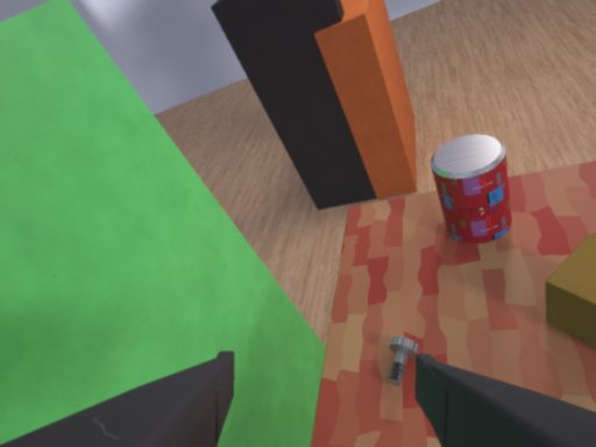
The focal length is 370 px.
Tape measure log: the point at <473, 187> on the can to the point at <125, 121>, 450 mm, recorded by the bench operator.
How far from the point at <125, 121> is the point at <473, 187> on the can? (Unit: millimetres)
450 mm
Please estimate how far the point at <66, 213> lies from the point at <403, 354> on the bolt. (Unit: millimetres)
393 mm
